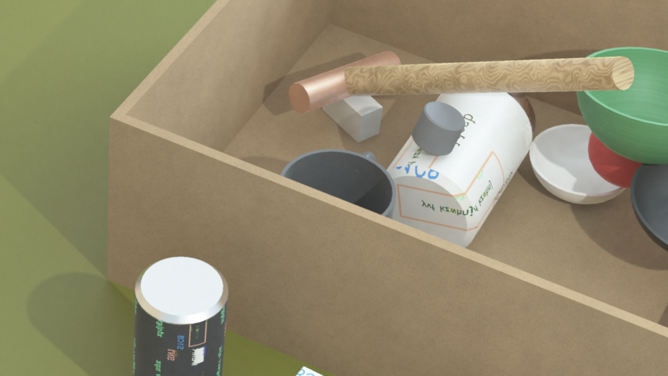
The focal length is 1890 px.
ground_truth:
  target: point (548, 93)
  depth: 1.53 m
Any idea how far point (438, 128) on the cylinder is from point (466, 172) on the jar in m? Straight line: 0.04 m.
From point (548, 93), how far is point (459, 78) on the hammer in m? Straight line: 0.19 m.
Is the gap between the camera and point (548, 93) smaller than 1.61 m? Yes.
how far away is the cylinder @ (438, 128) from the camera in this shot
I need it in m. Depth: 1.33 m.
